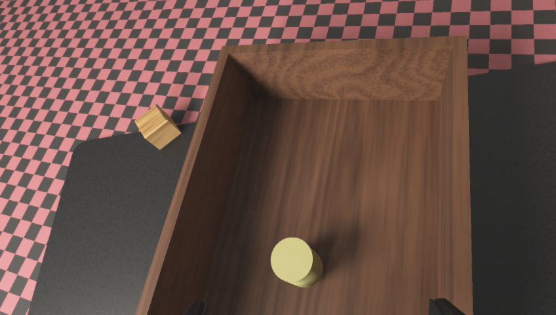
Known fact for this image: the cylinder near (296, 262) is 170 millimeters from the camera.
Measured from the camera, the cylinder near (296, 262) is 170 millimeters away.
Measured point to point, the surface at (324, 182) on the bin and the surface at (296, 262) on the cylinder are 66 millimeters apart.
